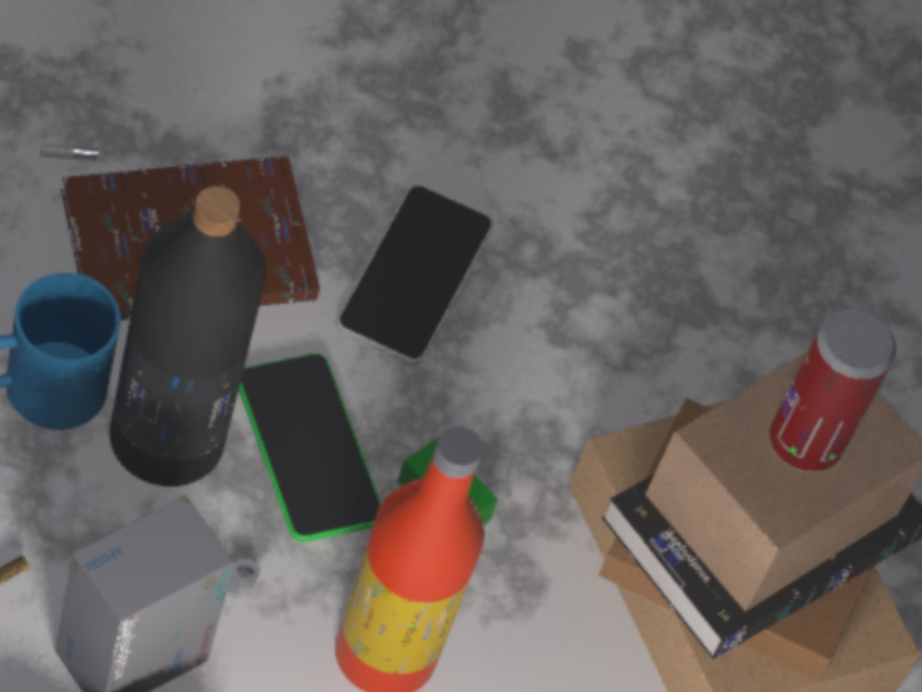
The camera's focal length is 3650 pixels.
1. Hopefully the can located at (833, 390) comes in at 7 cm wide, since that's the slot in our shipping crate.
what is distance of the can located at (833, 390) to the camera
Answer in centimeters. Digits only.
242
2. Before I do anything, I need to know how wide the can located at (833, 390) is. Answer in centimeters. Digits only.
5
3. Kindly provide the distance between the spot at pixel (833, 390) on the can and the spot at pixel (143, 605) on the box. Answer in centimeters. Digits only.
48
